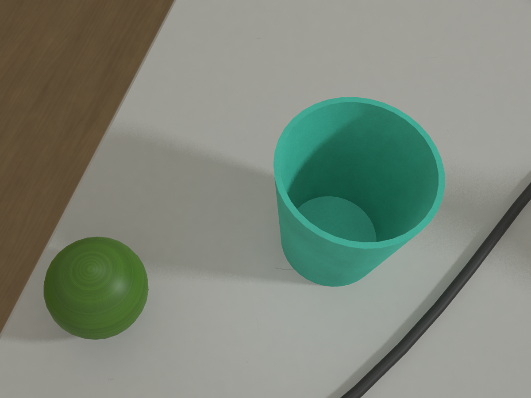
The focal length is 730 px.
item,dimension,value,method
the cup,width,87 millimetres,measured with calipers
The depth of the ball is 329 millimetres.
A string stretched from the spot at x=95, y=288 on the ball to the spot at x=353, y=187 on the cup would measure 151 millimetres.
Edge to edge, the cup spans 87 millimetres.
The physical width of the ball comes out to 47 millimetres.
